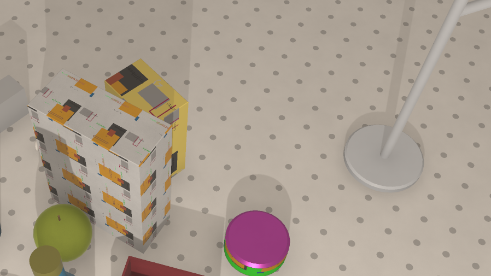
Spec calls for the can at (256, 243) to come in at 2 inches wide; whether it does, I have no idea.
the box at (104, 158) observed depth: 29.9 inches
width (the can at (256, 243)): 3.2 inches
